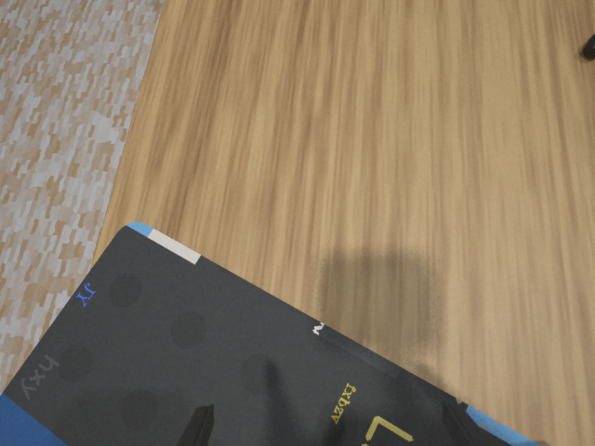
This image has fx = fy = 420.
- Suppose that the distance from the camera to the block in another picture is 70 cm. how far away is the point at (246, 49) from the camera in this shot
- approx. 28.2 cm
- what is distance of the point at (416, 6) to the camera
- approx. 27.8 cm
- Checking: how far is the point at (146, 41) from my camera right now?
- approx. 156.2 cm
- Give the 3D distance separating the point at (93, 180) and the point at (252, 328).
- approx. 133.8 cm
